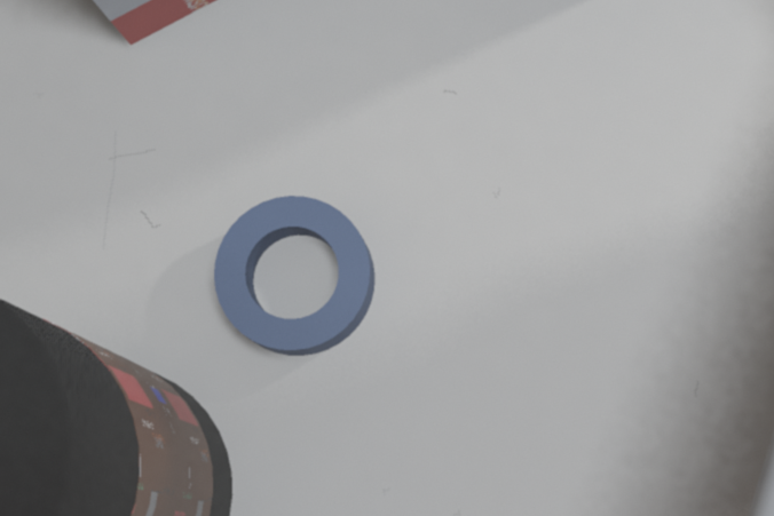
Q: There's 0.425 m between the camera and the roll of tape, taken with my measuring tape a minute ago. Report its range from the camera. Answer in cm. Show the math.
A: Depth ≈ 42.5 cm (as stated)
Answer: 42.5 cm
